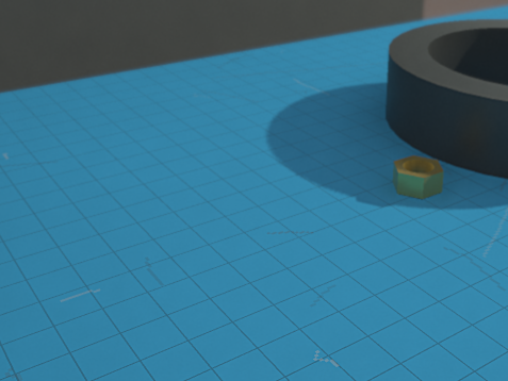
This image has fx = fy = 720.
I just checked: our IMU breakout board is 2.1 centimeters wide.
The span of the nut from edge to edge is 1.4 centimeters.
